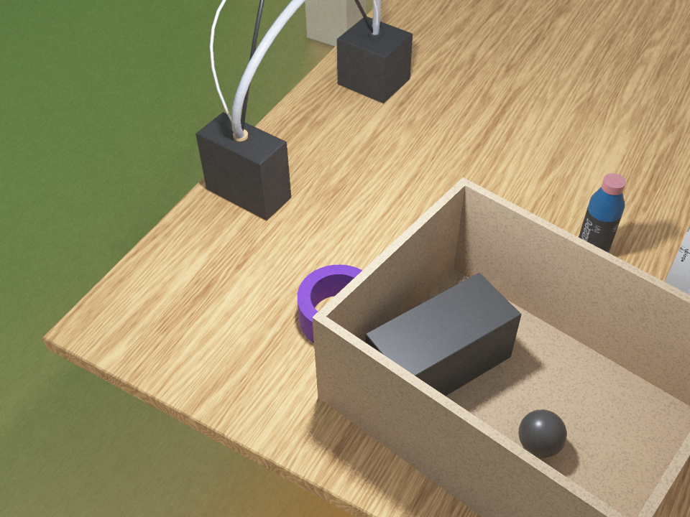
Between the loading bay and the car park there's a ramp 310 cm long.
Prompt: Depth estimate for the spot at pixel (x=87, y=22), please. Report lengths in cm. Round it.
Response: Approximately 277 cm

